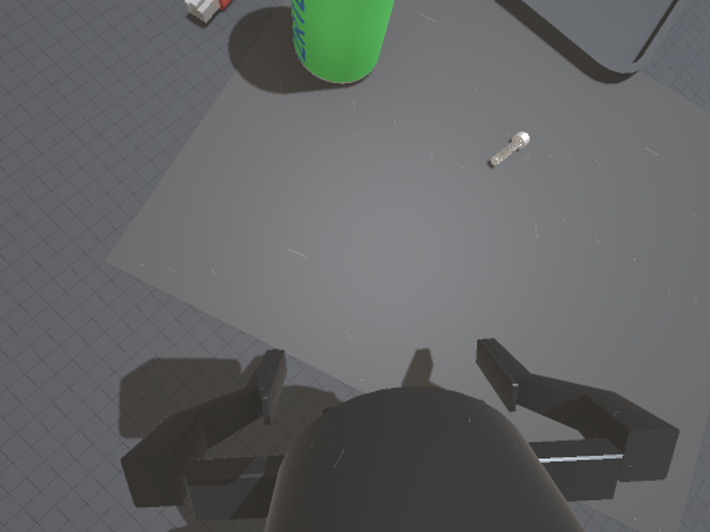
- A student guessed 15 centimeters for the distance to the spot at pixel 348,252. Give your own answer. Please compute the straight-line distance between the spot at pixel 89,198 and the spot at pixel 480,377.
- 23.7 centimeters
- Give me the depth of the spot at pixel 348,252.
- 18.6 centimeters
